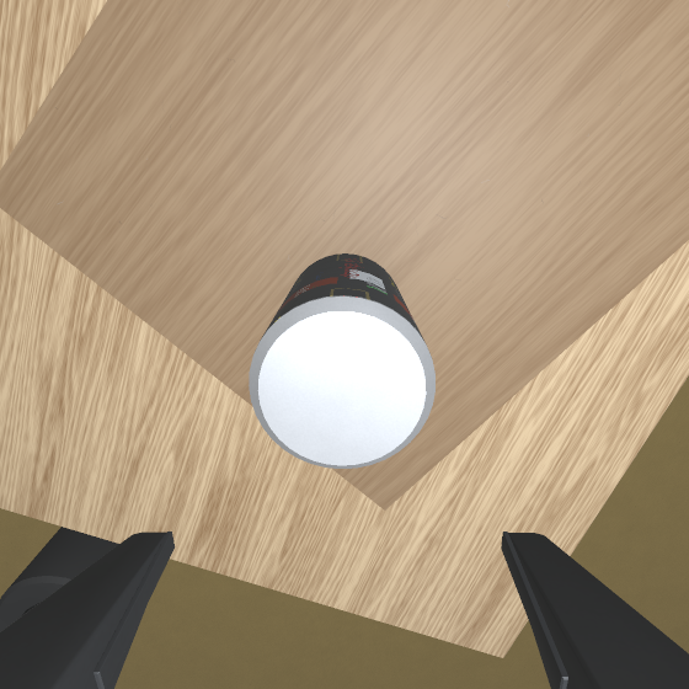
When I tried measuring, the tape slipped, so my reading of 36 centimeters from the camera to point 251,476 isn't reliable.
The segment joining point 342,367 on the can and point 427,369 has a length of 2.9 centimeters.
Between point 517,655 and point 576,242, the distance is 144.8 centimeters.
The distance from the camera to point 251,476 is 31.3 centimeters.
